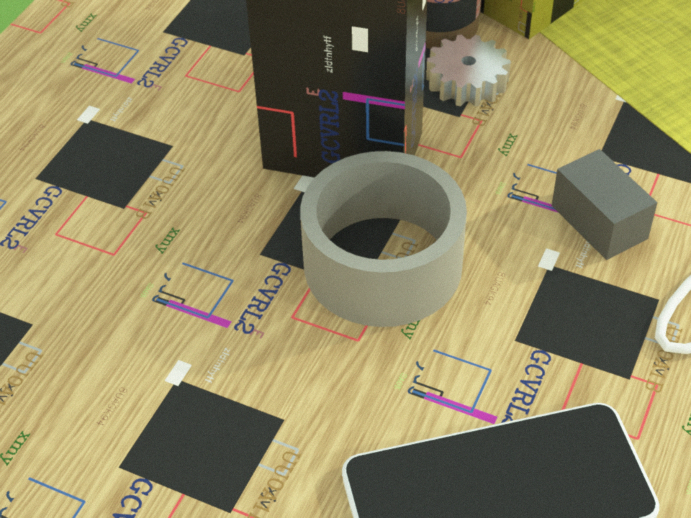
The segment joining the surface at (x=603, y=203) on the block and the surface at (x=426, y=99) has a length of 16 centimeters.
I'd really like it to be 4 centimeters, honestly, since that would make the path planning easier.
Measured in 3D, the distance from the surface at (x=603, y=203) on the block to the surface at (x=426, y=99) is 16 centimeters.
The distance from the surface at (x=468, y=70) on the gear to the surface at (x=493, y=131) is 5 centimeters.
